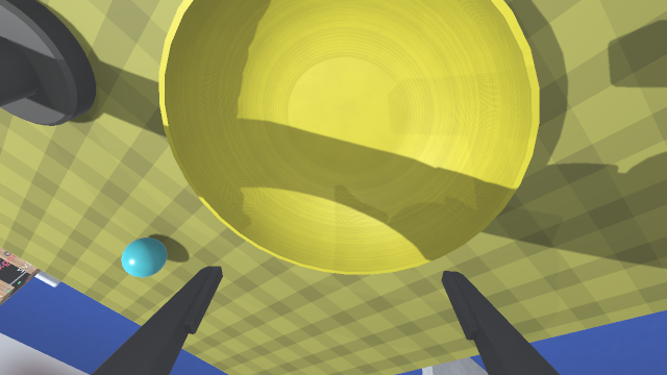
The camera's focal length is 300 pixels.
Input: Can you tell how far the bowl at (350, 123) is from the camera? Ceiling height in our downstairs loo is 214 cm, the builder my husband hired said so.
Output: 21 cm
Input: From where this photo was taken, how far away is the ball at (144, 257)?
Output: 29.5 cm
